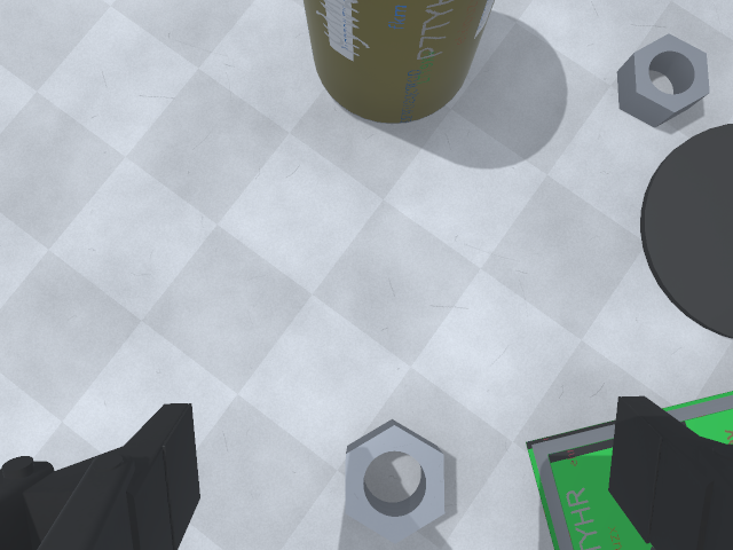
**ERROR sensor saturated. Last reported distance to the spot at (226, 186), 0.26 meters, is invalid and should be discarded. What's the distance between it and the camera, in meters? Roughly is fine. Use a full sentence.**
The camera is separated from the spot at (226, 186) by 0.25 meters.

